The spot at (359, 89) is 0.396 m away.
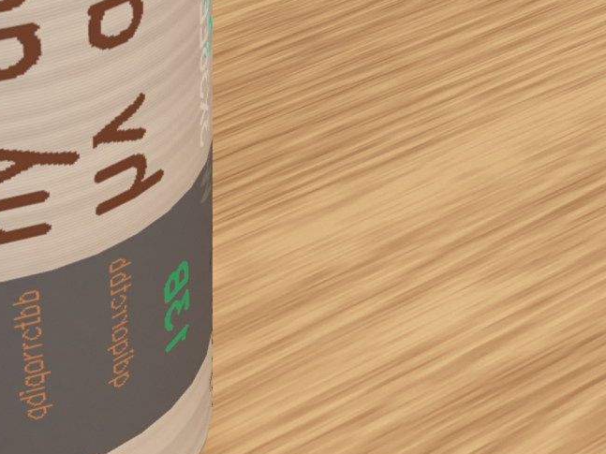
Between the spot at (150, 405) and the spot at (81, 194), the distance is 0.044 m.
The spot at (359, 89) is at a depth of 0.396 m.
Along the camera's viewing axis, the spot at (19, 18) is 0.22 m out.
